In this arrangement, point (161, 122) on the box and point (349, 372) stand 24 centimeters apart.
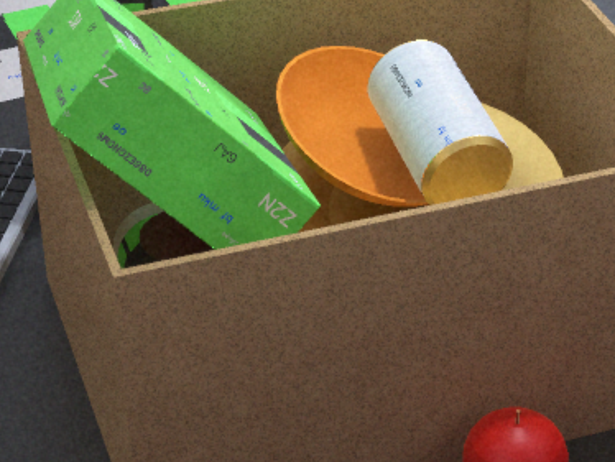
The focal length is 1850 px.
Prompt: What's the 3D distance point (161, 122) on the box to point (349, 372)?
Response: Straight-line distance, point (161, 122) on the box to point (349, 372): 24 centimeters.

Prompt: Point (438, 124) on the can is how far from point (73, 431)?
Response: Measured in 3D, the distance from point (438, 124) on the can to point (73, 431) is 39.6 centimeters.

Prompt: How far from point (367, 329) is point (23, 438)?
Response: From point (23, 438) to point (367, 329) it is 33.4 centimeters.

